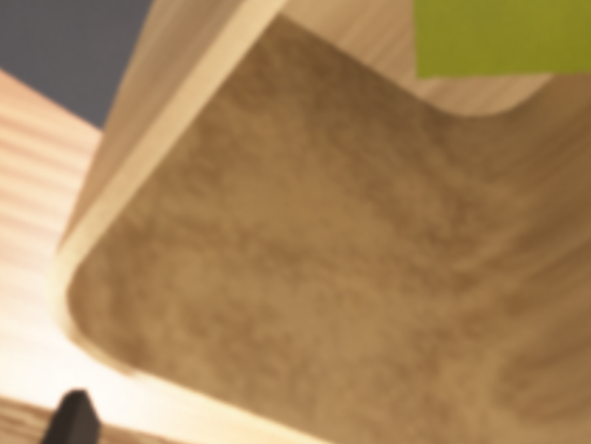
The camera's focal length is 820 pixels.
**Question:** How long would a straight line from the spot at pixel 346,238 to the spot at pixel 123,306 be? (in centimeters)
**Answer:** 4.2 cm.

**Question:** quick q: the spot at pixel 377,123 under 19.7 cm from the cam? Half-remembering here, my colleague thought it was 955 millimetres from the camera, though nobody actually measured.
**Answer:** Yes.

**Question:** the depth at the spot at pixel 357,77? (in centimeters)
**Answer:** 15.7 cm.

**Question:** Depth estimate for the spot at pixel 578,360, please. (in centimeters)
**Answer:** 12 cm.

